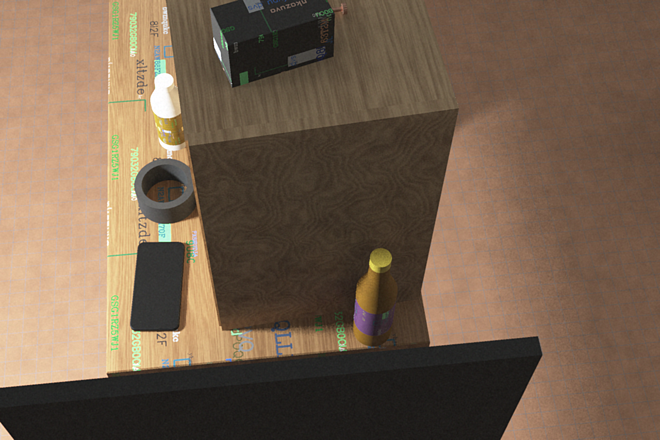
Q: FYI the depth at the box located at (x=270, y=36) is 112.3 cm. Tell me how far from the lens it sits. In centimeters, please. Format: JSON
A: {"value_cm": 112.3}
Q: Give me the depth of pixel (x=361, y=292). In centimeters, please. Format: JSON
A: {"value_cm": 142.1}
